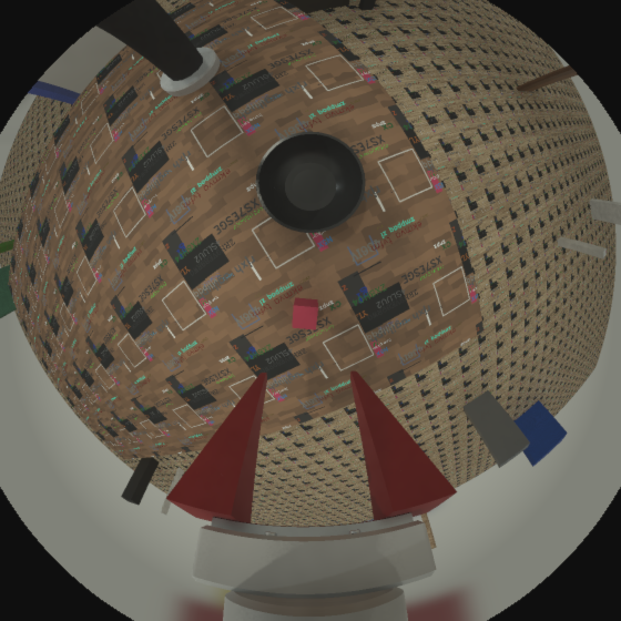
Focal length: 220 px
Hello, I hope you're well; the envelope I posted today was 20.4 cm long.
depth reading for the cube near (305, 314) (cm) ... 25.6
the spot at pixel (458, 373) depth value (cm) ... 139
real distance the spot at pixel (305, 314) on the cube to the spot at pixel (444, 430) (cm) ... 223.4
